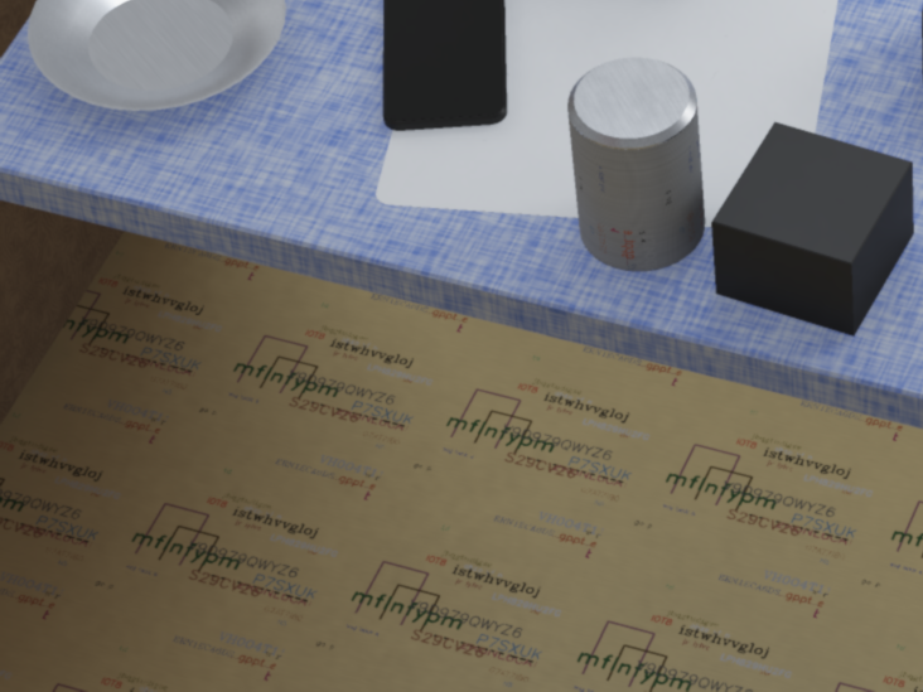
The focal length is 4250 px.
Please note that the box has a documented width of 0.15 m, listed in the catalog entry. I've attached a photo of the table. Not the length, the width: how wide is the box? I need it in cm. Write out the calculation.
Actual span ≈ 15.0 cm (given)
No estimate is needed, so the answer is 15.0 cm.
